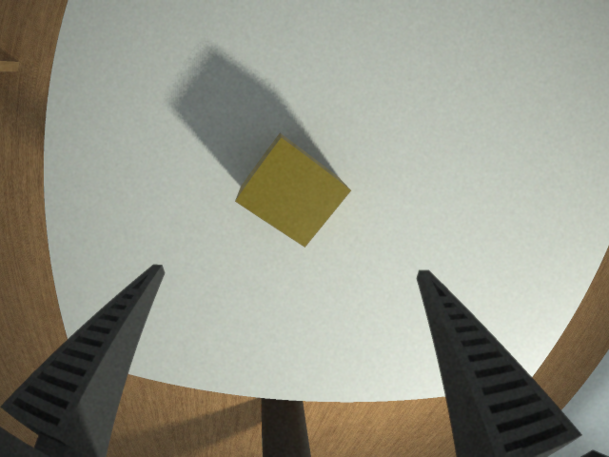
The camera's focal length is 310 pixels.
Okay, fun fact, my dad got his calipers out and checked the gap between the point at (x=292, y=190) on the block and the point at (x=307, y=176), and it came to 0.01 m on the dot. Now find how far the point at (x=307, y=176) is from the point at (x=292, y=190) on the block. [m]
0.01 m
